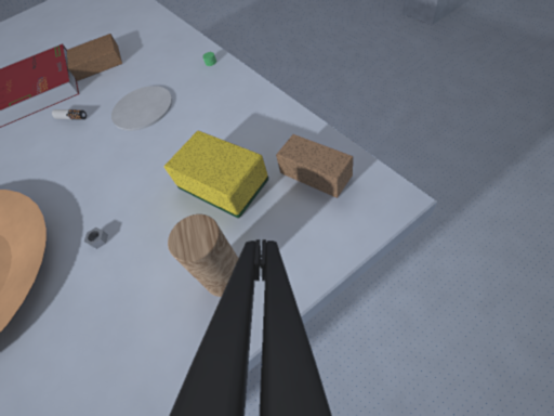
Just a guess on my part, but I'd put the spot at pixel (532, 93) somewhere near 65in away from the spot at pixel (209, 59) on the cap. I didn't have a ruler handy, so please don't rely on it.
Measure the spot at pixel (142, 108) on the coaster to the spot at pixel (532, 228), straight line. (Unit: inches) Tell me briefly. roughly 44.7in
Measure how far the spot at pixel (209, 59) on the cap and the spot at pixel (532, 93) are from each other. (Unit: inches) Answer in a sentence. My estimate is 54.6in.
